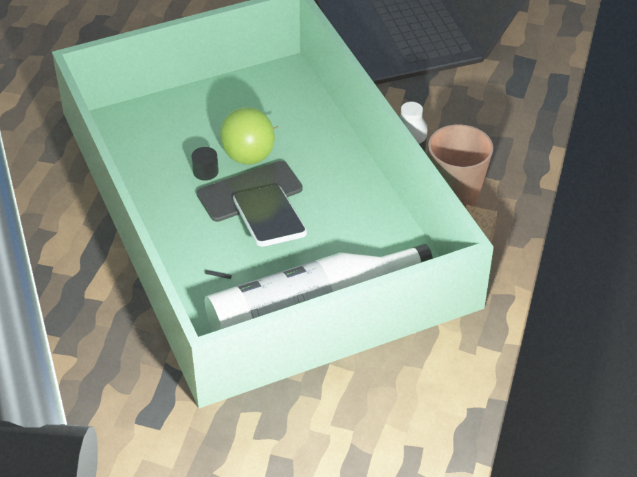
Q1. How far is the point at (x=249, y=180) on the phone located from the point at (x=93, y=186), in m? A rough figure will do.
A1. 0.2 m or so.

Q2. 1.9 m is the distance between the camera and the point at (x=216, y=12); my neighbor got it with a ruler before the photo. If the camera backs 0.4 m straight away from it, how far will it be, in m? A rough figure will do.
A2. That would be 2.3 m.

